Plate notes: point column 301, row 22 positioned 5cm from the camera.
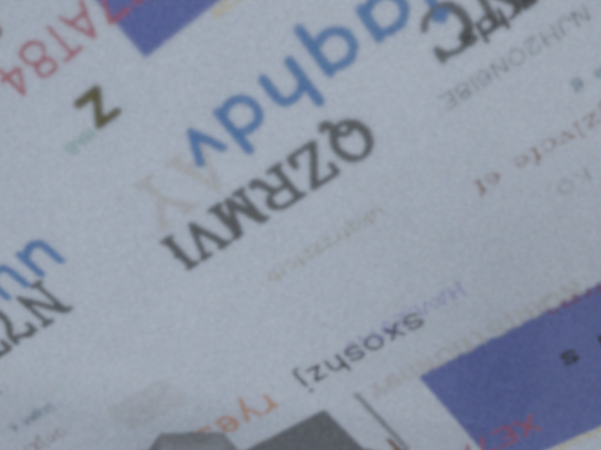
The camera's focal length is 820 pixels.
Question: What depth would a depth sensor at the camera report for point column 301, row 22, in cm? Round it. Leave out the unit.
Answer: 5

